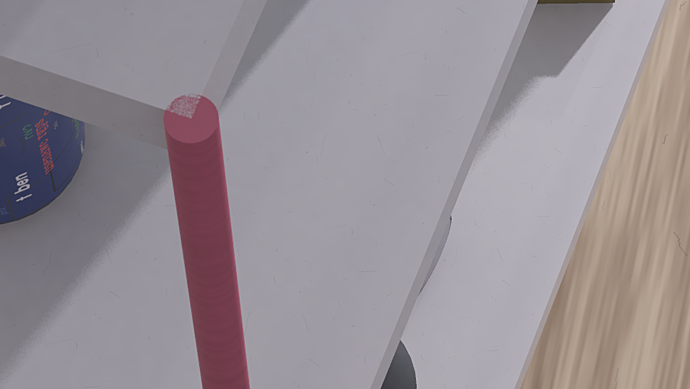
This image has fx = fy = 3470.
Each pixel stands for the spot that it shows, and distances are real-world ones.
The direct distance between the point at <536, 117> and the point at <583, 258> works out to 57 millimetres.
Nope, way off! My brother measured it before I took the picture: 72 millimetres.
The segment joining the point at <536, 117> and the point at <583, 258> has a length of 72 millimetres.
